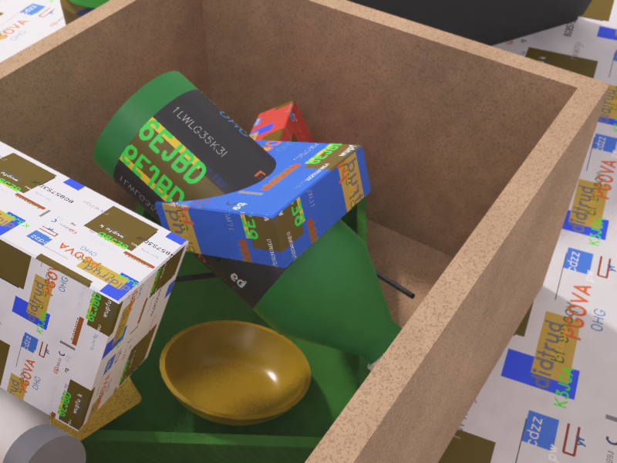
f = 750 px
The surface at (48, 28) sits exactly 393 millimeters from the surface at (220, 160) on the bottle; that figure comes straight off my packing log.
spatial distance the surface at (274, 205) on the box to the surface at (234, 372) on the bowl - 124 millimeters
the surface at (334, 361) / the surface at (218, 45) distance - 193 millimeters
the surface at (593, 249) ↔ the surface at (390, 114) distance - 149 millimeters
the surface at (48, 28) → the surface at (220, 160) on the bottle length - 393 millimeters
